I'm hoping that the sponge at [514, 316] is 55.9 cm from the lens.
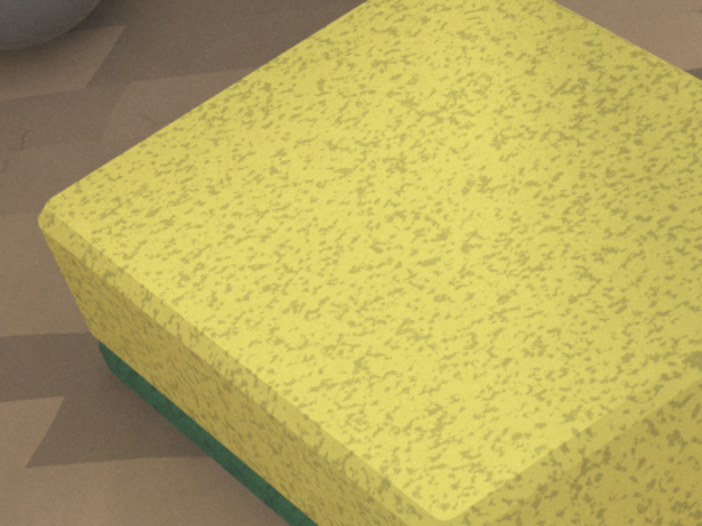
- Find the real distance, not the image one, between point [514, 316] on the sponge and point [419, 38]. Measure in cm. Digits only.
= 7.3
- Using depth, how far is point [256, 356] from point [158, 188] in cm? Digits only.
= 4.9
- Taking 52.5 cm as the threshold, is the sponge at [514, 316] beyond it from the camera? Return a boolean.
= false
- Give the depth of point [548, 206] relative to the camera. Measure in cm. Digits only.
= 44.5
